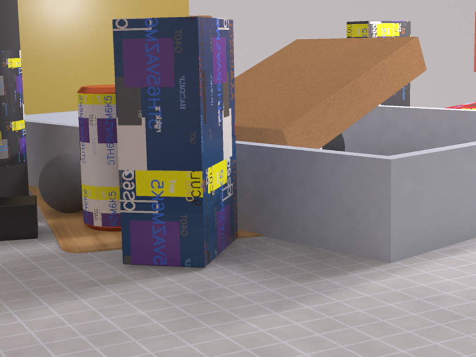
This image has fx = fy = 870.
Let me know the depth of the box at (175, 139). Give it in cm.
60.1 centimetres.
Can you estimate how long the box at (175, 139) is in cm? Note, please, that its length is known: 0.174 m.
17.4 centimetres.
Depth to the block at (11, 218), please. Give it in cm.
71.6 centimetres.
